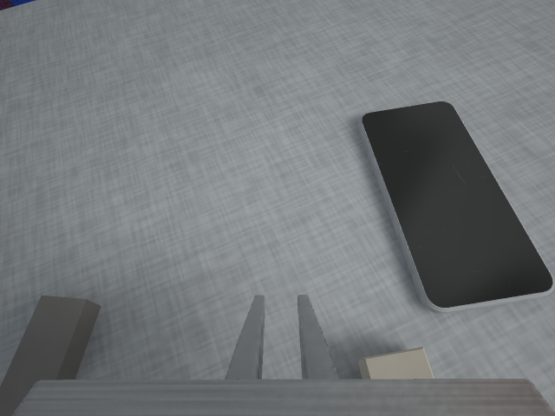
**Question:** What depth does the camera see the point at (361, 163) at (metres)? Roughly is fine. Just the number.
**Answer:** 0.25

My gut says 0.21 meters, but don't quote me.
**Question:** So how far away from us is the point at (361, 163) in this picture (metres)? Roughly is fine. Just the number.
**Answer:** 0.25

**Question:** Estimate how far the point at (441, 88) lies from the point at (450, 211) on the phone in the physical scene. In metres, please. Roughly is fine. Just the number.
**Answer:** 0.13

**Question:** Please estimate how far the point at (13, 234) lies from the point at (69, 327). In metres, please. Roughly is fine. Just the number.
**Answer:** 0.1

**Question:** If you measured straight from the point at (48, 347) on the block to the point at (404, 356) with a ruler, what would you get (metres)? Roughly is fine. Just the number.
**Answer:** 0.19

